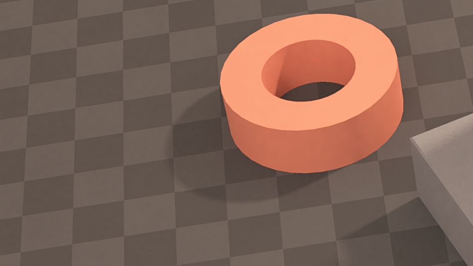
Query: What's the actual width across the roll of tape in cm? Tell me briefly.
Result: In reality, the roll of tape is 5.9 centimeters wide.
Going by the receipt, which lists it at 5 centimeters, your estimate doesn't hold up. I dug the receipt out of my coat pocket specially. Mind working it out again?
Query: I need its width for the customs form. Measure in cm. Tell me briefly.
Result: Edge to edge, the roll of tape spans 5 centimeters.
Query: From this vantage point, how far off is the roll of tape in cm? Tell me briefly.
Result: The depth of the roll of tape is 55.1 centimeters.
